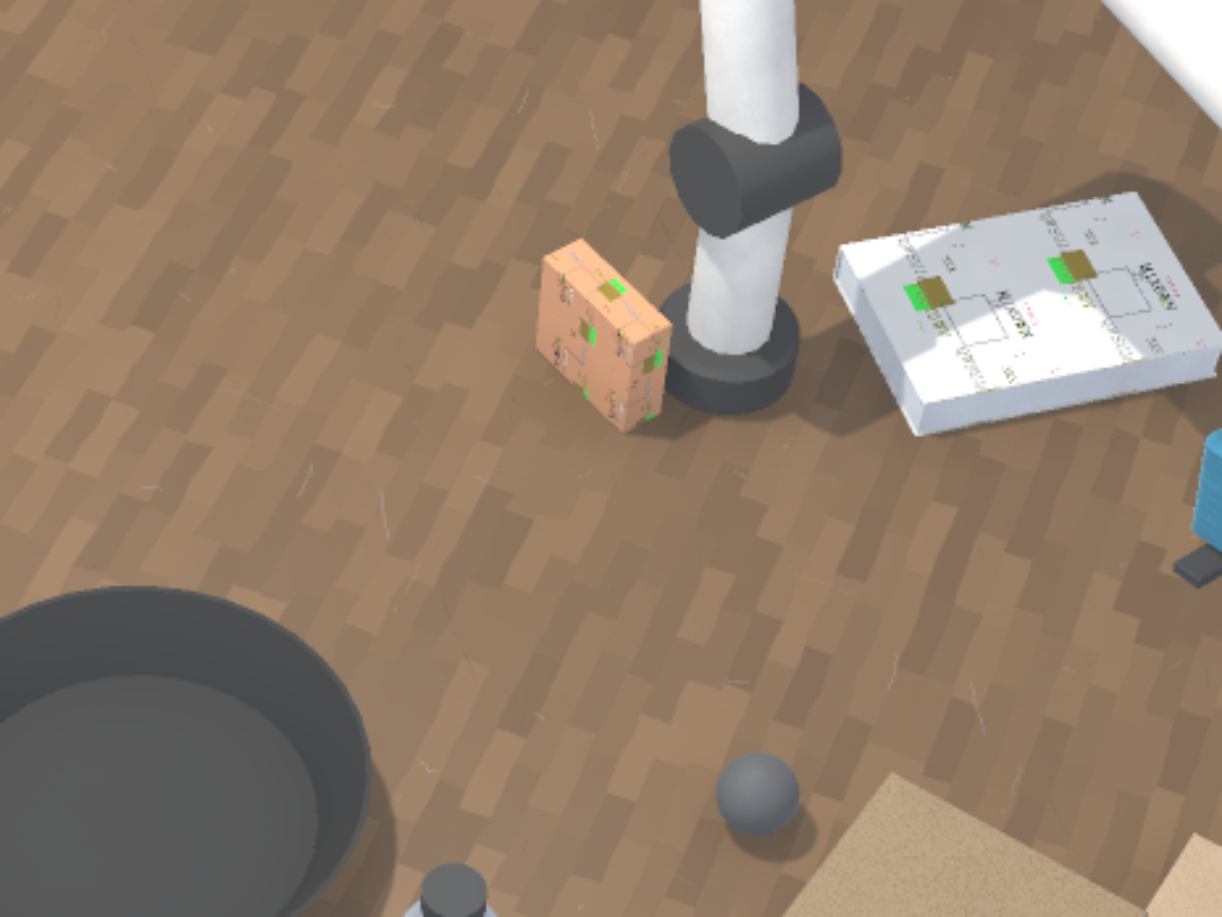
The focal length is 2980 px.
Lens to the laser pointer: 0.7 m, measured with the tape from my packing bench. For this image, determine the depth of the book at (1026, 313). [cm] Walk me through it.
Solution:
Physical size: about 19.8 cm
Edges: (868, 342), (1187, 279)
Size in pixels = sqrt((1187 - 868)^2 + (342 - 279)^2) = 325 px
Distance = focal length * physical size / size in pixels = 2980 * 19.8 / 325 = 181.6 cm
